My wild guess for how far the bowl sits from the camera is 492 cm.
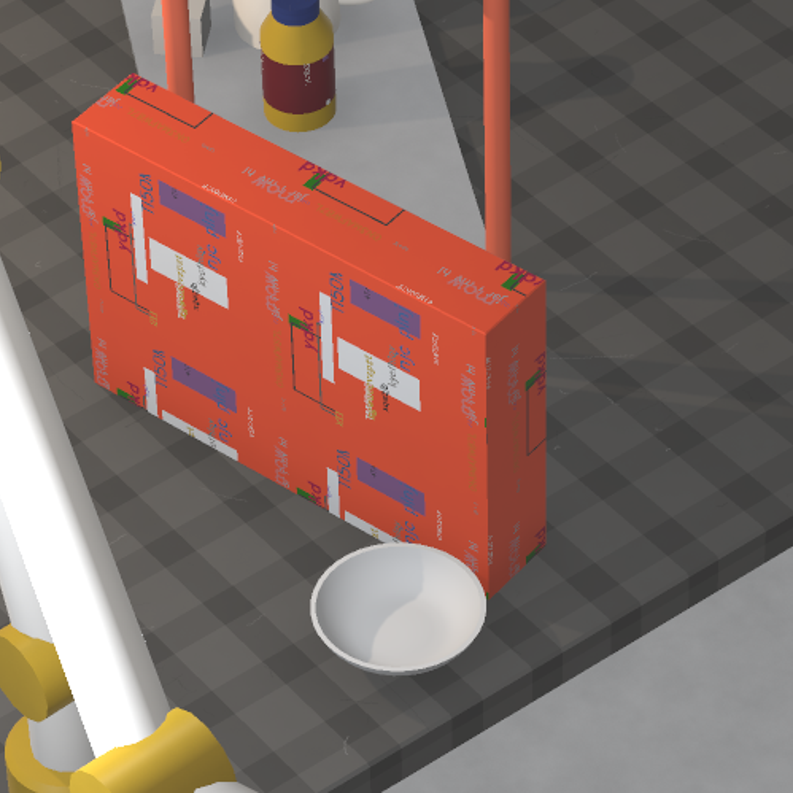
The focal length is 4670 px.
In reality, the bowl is 10 cm wide.
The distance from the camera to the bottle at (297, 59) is 290 cm.
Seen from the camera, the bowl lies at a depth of 263 cm.
